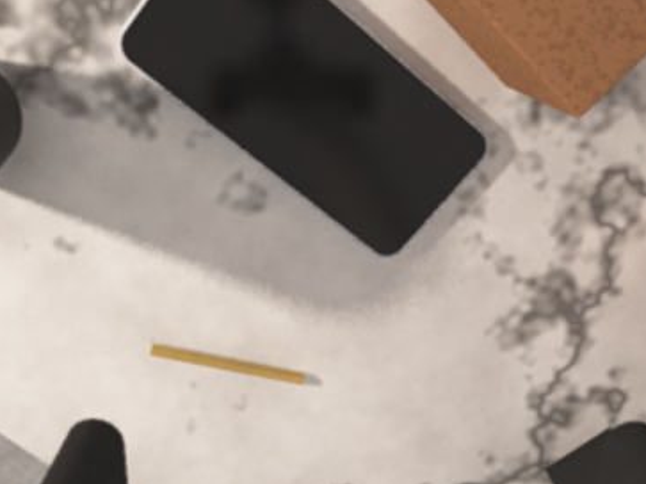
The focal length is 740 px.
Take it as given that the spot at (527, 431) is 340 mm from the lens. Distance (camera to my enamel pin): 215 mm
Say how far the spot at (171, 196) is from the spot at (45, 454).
134 mm
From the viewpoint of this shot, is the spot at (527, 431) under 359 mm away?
Yes.
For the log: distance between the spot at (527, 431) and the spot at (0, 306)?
It comes to 237 mm.
